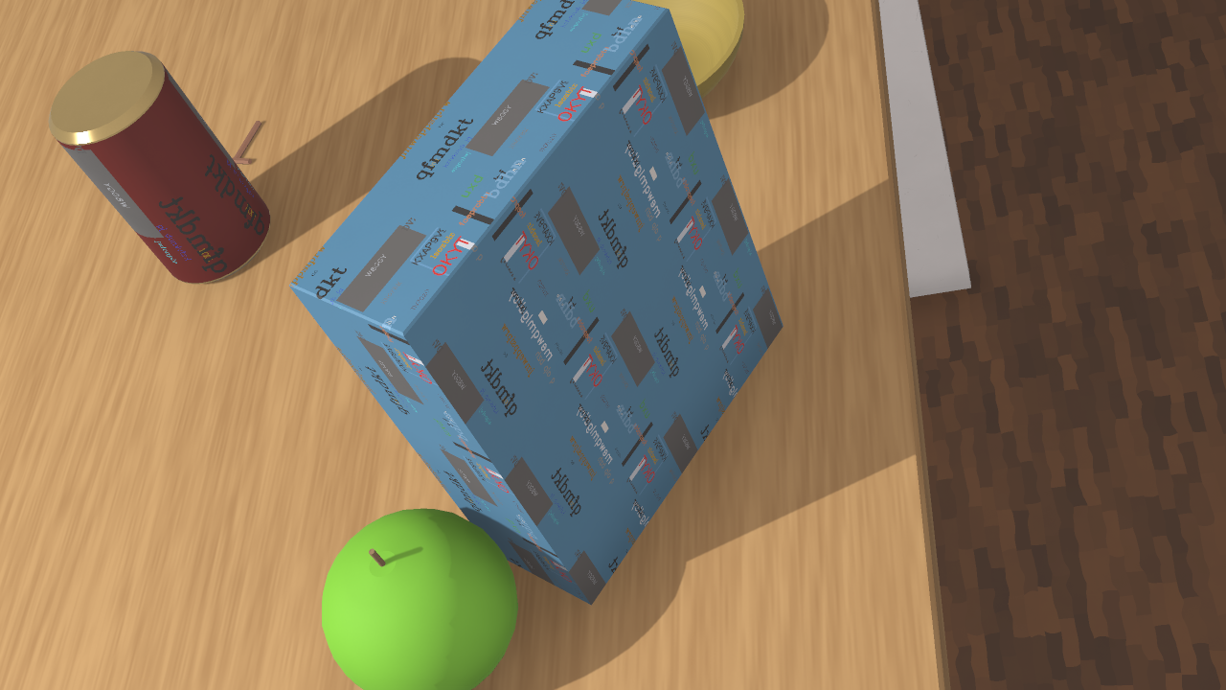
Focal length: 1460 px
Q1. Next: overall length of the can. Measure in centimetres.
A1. 13.3

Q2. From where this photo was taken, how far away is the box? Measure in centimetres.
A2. 52.6

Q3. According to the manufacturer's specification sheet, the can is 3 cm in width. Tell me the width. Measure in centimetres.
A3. 3

